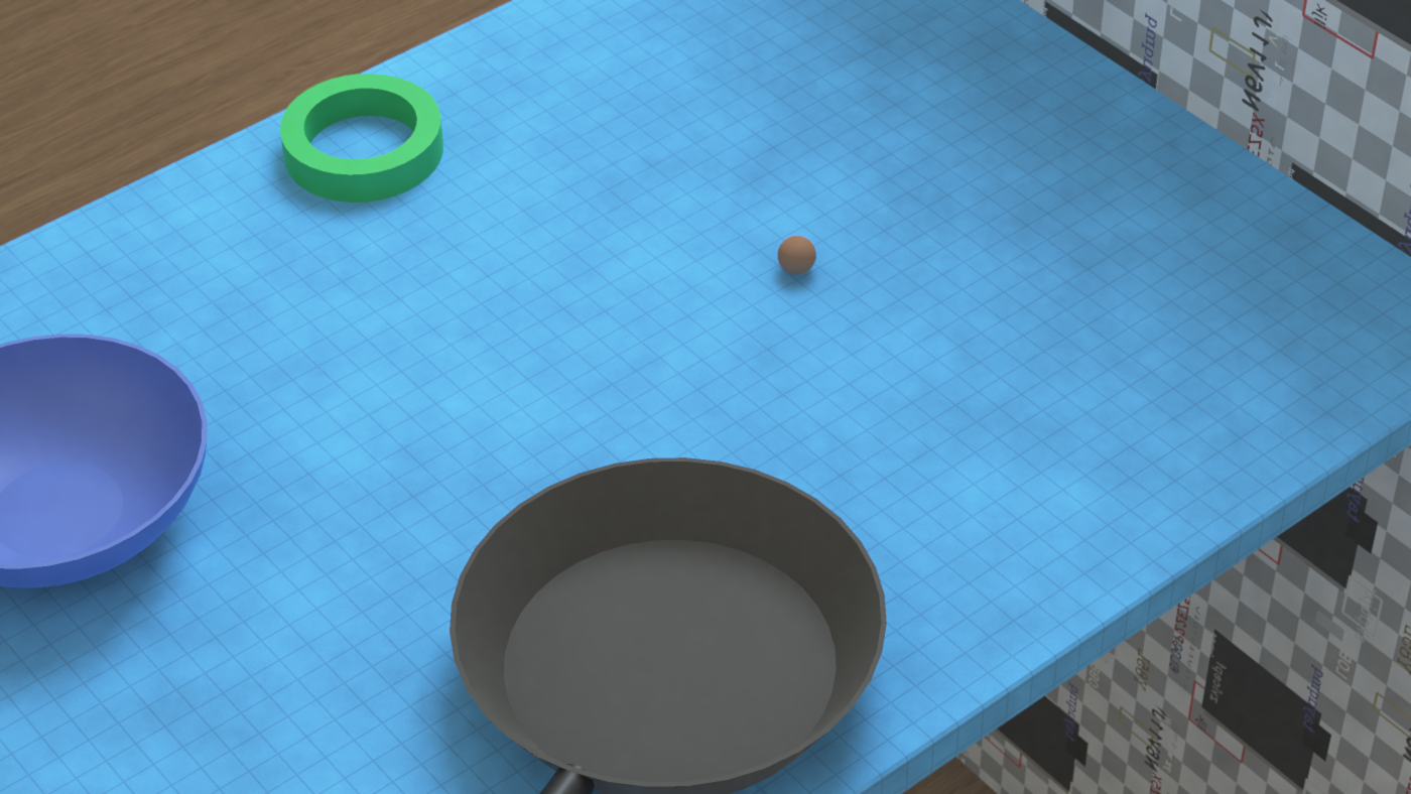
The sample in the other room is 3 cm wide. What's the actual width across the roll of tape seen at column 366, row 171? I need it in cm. 11 cm.
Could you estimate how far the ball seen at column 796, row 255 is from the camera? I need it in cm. 181 cm.
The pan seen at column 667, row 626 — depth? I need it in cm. 161 cm.
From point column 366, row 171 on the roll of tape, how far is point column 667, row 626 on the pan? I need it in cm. 43 cm.
